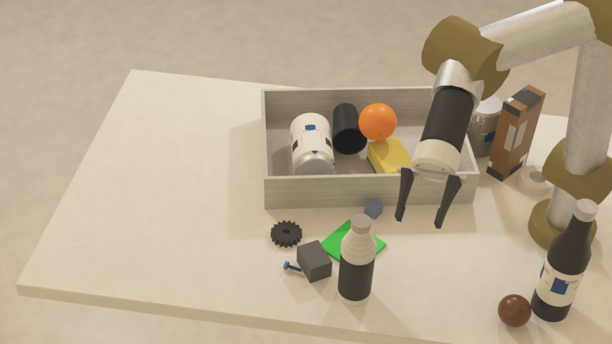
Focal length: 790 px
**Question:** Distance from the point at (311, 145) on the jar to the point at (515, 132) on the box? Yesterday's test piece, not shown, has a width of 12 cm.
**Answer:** Approximately 36.3 cm.

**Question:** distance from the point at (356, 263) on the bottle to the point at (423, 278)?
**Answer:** About 17.2 cm, straight-line.

